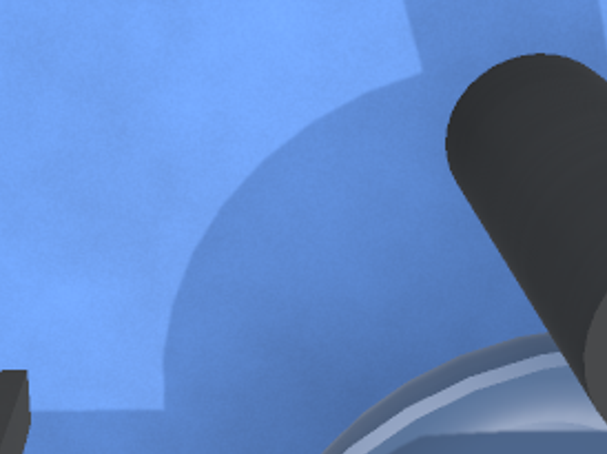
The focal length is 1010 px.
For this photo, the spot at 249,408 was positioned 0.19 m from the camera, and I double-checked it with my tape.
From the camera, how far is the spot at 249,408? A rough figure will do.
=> 0.19 m, going by the figure you gave.
